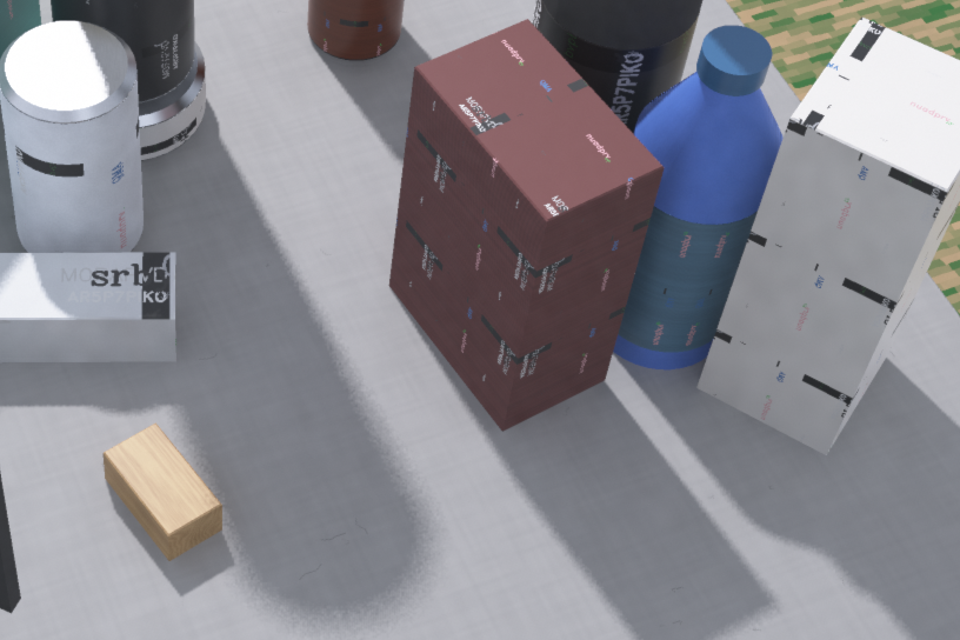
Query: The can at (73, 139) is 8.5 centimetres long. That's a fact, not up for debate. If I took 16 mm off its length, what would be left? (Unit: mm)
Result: 69 mm
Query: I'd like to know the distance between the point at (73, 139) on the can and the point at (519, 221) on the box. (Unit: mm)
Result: 158 mm
